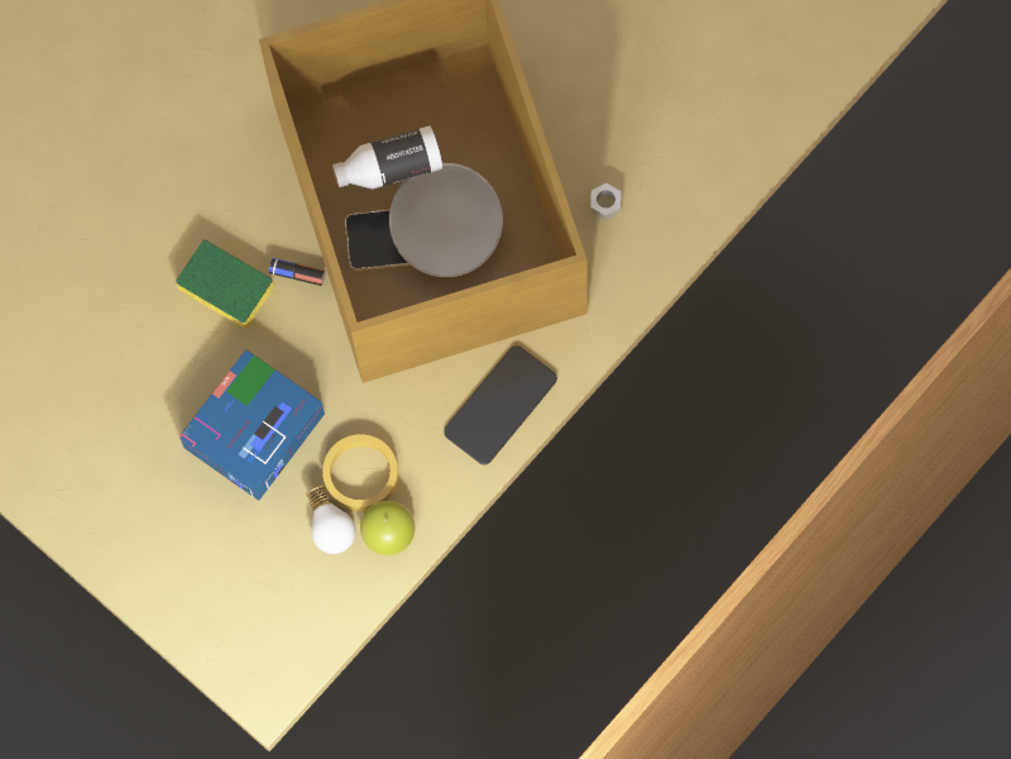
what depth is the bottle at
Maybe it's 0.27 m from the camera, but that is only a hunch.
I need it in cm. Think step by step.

Physical span ≈ 5.4 cm
Edges: (380, 141), (392, 182)
Span in the image = √((392 - 380)² + (182 - 141)²) = 43 px
Focal length ≈ 3530 px
Depth = focal length × physical span / span in the image = 3530 × 5.4 / 43 = 443.3 cm
